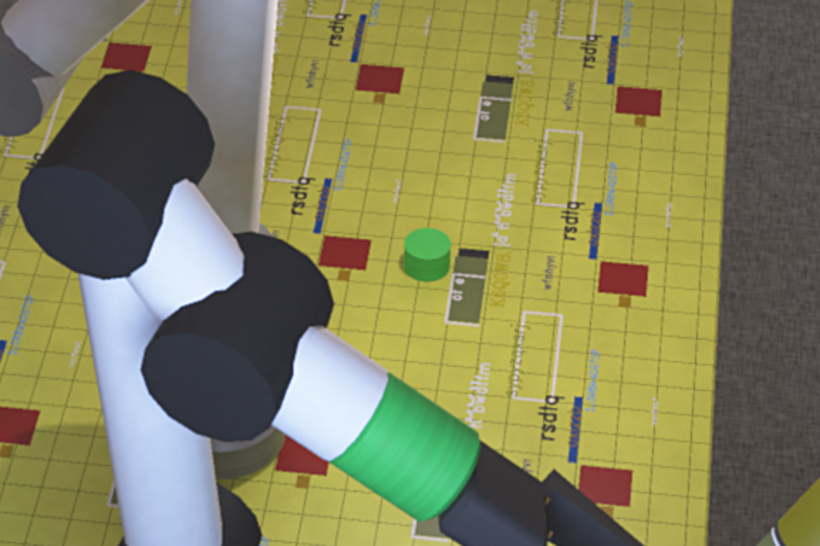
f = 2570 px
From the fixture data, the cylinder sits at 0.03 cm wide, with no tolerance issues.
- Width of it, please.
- It looks closer to 0.03 meters, so I'd double-check that 0.03 cm.
